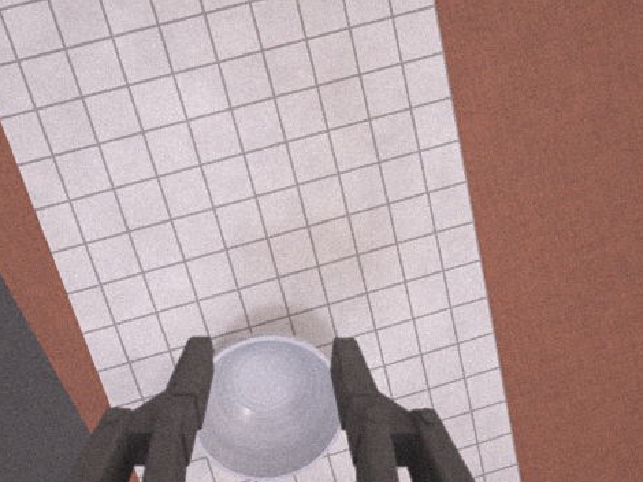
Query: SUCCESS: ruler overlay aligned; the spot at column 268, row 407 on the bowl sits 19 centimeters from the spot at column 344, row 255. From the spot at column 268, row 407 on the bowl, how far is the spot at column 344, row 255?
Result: 19 centimeters
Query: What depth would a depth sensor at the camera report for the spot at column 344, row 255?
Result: 36.8 centimeters
